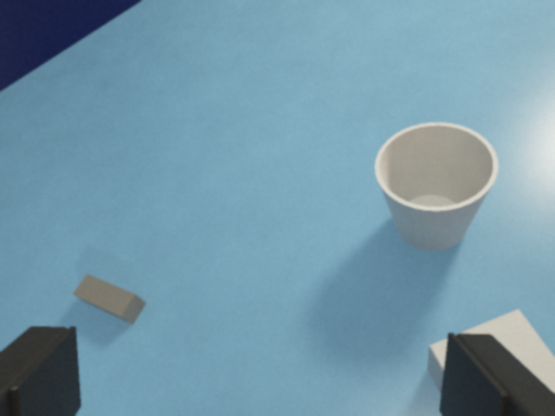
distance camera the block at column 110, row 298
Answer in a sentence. I'd say 15.8 inches.
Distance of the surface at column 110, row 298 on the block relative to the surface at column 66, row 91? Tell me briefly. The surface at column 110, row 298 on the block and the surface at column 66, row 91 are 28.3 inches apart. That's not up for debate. 28.3 inches, as you mentioned.
